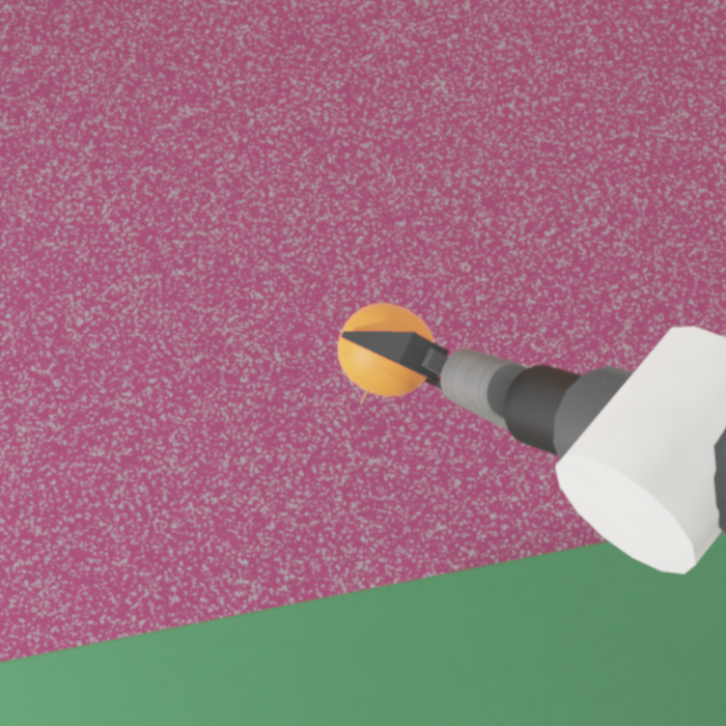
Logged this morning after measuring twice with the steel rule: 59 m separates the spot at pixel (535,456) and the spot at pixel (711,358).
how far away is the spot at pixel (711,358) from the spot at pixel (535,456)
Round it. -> It looks closer to 59 in, so I'd double-check that 59 m.
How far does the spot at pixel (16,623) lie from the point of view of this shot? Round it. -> 101 in
